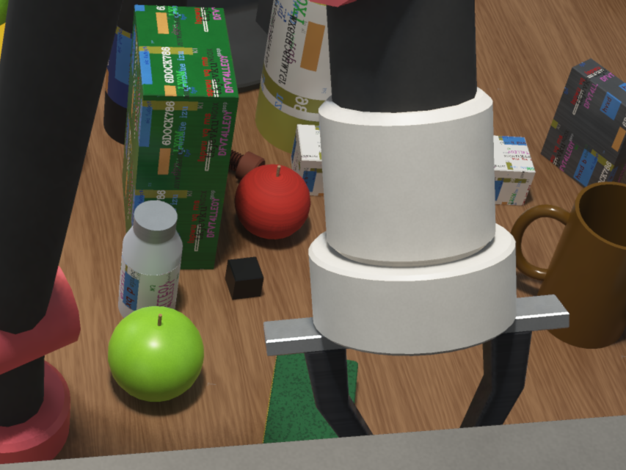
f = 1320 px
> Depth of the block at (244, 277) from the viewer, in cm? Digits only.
99
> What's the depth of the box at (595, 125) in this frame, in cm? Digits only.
112
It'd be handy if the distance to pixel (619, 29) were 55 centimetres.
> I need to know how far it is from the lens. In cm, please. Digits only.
134.5
